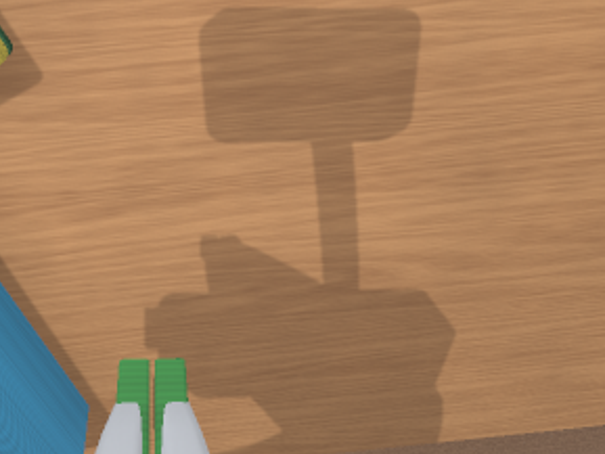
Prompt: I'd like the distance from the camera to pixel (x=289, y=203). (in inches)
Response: 8.5

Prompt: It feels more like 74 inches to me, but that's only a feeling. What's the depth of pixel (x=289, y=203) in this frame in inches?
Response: 8.5

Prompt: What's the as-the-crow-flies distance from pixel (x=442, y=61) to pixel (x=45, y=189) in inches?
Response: 6.3

